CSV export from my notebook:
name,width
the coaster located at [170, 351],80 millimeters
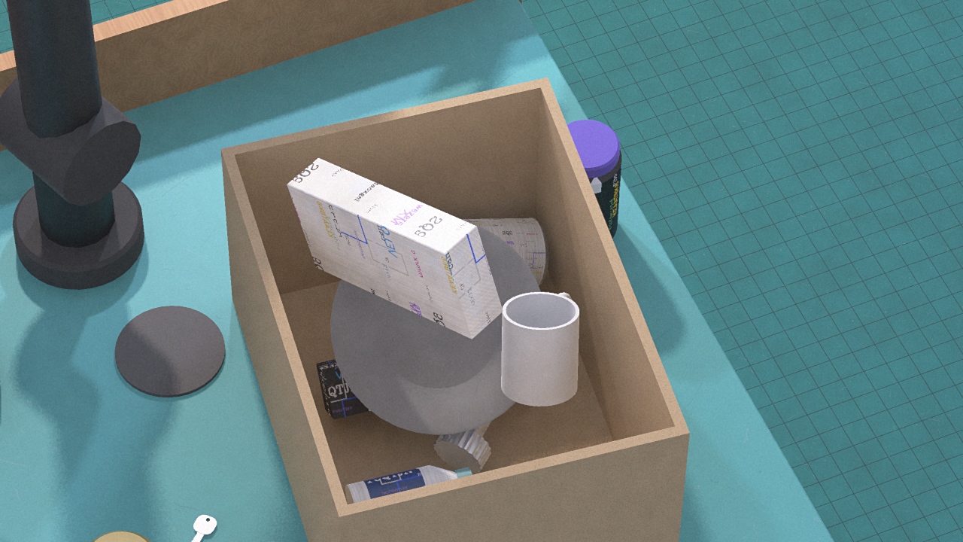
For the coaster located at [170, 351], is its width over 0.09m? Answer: No.
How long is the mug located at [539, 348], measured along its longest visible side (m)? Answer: 0.08m.
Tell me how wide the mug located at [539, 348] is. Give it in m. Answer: 0.05m.
